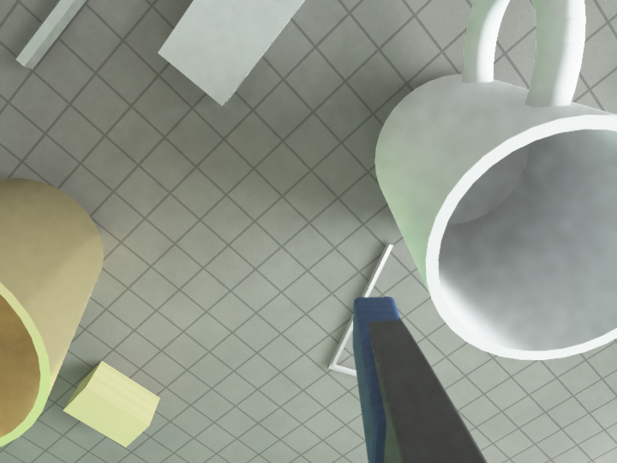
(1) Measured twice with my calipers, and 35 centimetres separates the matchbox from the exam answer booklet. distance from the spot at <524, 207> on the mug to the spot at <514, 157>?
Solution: around 2.2 centimetres
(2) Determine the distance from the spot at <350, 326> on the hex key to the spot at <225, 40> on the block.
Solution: around 13.9 centimetres
